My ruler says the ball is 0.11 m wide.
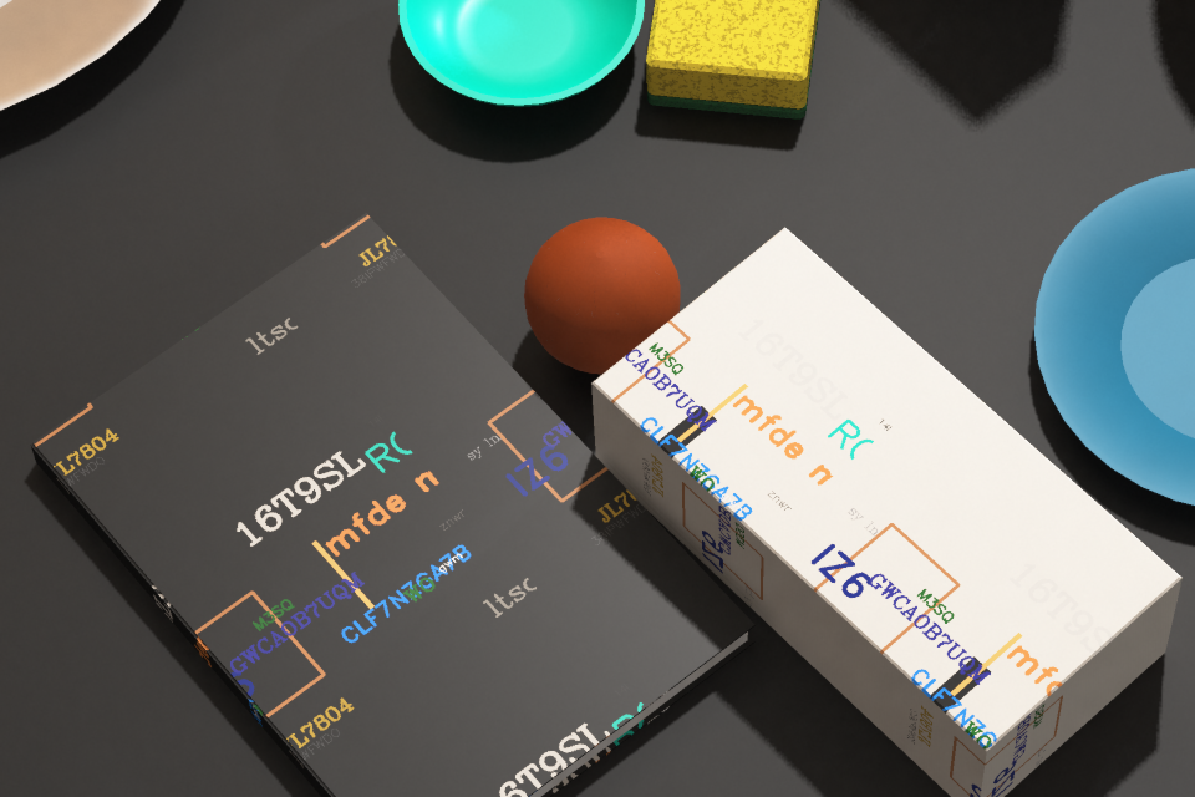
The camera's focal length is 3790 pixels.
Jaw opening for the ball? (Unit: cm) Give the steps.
True size = 11.0 cm (from the question)
No estimate is needed, so the answer is 11.0 cm.
